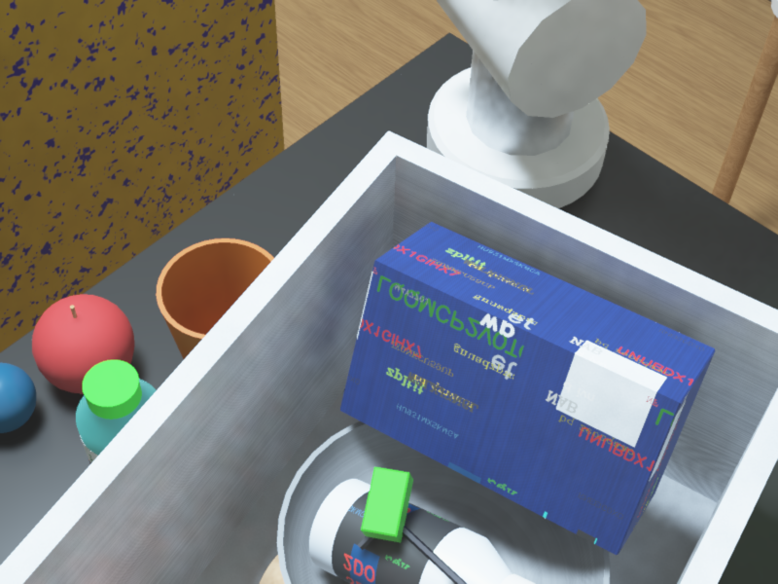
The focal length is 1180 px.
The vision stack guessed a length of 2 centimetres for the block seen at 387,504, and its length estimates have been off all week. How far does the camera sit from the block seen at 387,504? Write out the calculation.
True size ≈ 3.4 cm
Edge pixels: (380, 539), (394, 470)
Apparent size = √((394 − 380)² + (539 − 470)²) = 70 px
Distance from the camera = focal length × true size ÷ apparent size = 1180 × 3.4 ÷ 70 = 57.3 cm
